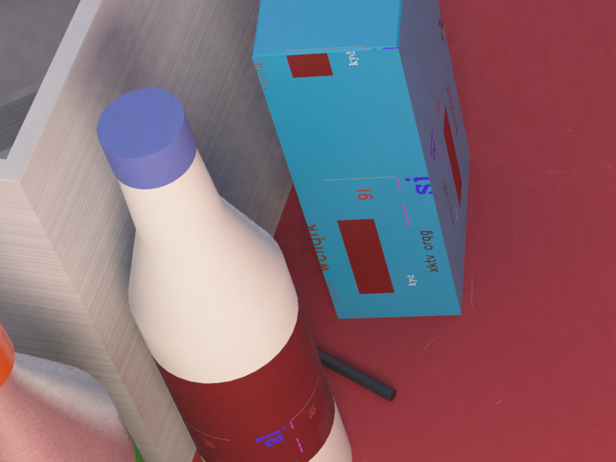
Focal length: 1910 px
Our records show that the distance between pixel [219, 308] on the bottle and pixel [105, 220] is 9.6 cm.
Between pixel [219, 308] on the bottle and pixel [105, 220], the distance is 9.6 cm.
